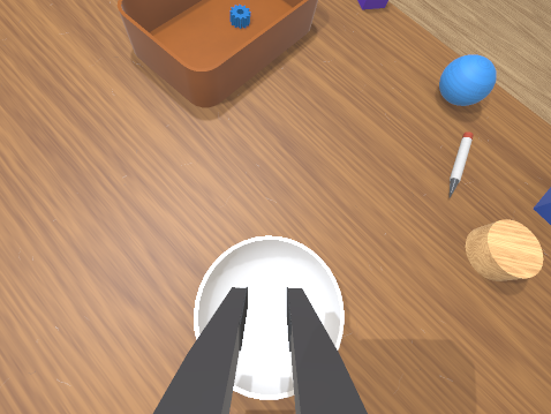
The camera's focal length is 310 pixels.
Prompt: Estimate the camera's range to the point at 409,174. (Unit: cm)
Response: 33.5 centimetres

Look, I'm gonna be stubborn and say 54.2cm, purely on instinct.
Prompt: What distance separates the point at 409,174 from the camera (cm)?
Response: 33.5 centimetres

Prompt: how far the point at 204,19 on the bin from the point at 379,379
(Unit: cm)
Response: 42.6 centimetres

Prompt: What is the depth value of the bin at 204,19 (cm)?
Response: 36.2 centimetres

